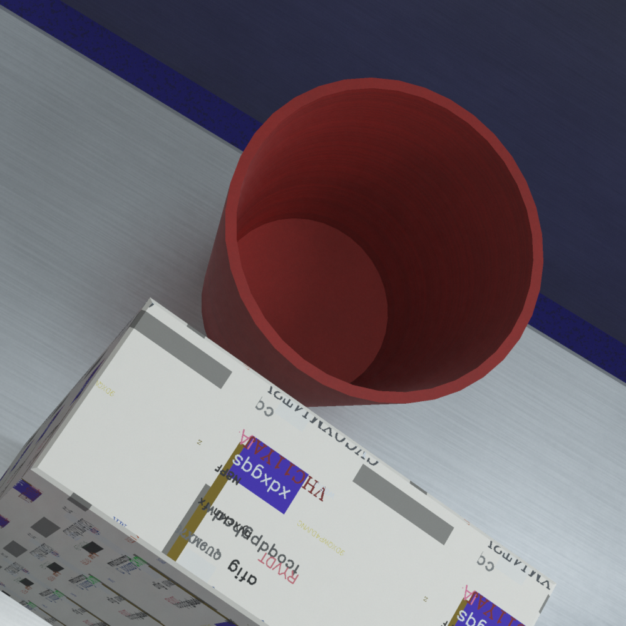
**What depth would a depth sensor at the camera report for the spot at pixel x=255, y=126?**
Somewhere near 120.1 centimetres.

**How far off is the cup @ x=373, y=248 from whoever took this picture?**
I'd estimate 50.2 centimetres.

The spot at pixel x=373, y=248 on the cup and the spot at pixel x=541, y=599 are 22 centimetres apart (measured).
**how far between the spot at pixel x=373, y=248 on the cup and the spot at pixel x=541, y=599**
It comes to 22 centimetres.

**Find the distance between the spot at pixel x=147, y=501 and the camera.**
That's 29.1 centimetres.

